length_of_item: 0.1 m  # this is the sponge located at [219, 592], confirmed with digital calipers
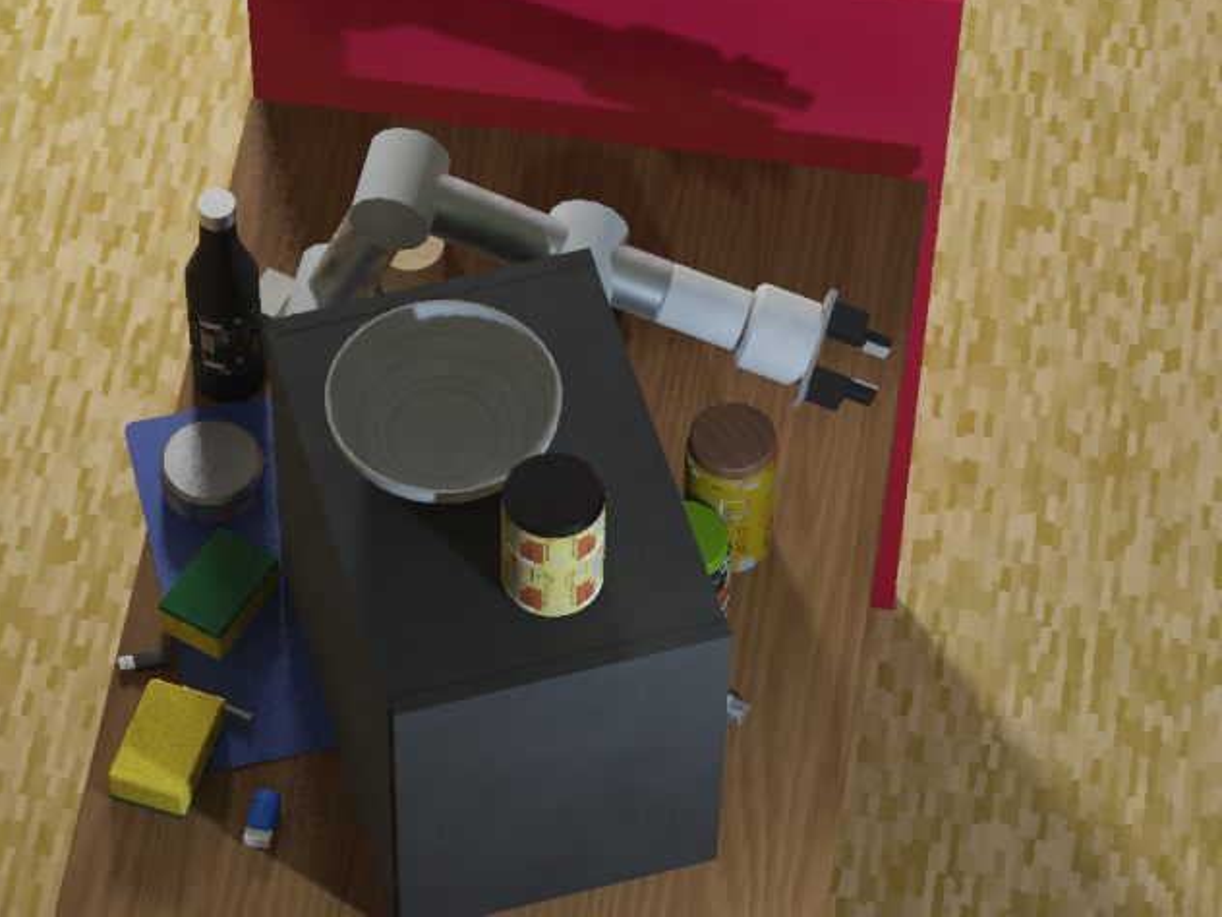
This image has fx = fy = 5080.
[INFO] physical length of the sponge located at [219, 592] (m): 0.1
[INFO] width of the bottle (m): 0.06
